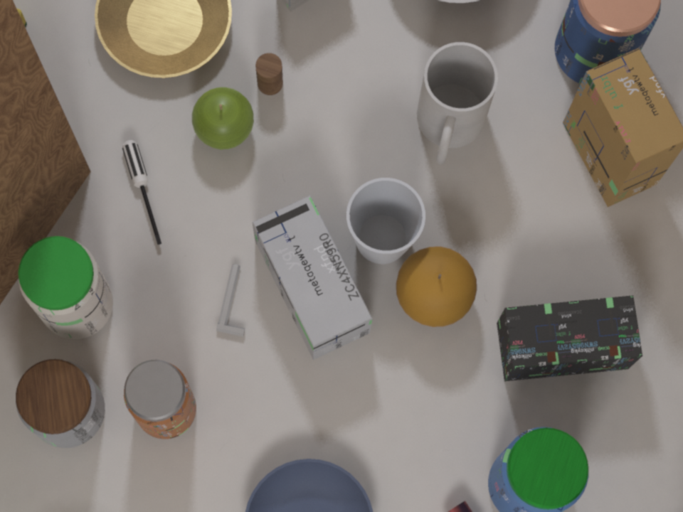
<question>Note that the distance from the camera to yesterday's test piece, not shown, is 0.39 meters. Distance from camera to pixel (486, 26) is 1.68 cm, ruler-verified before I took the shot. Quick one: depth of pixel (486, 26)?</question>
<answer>That 1.68 cm doesn't fit this picture. I'd estimate 1.68 meters.</answer>
